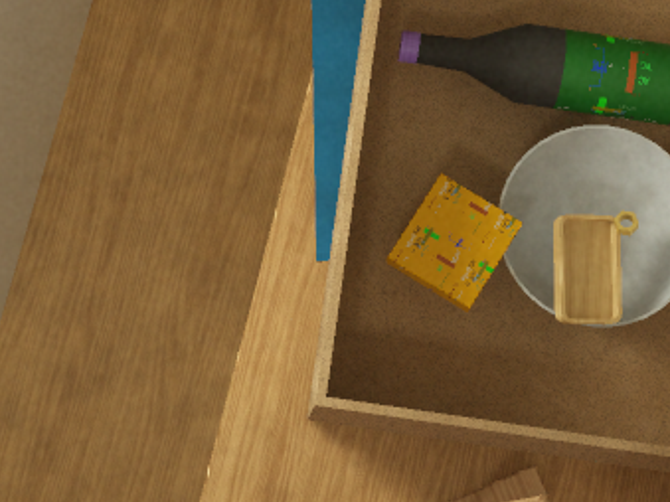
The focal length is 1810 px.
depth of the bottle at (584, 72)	1.68 metres
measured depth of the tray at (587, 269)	1.66 metres
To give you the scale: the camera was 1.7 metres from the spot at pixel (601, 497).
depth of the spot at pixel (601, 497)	1.7 metres
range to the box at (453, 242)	1.65 metres
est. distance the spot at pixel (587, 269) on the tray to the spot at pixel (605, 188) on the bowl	0.11 metres
